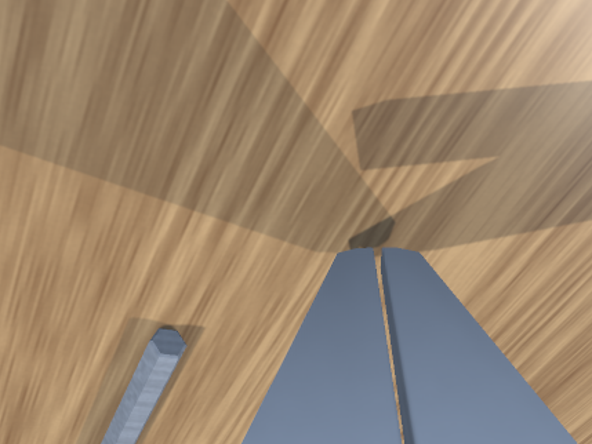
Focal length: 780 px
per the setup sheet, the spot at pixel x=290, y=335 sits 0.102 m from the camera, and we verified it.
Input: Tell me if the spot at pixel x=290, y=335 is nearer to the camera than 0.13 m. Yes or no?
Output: yes
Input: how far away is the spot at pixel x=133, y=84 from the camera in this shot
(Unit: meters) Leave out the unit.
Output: 0.069
